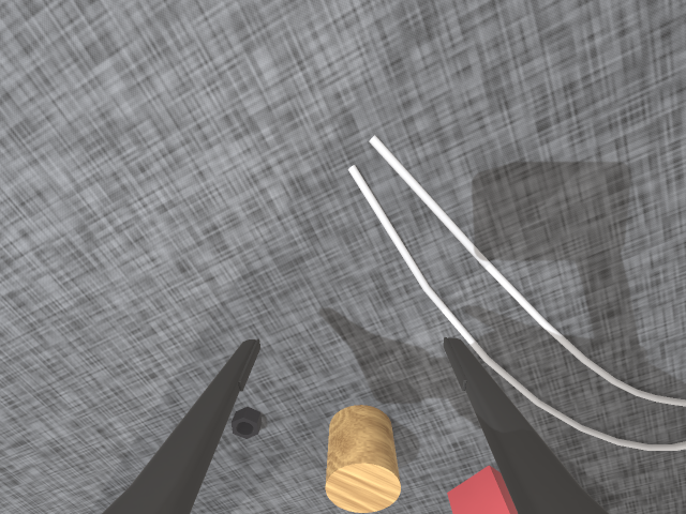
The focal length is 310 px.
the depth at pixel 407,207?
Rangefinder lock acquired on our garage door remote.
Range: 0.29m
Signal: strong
0.15m
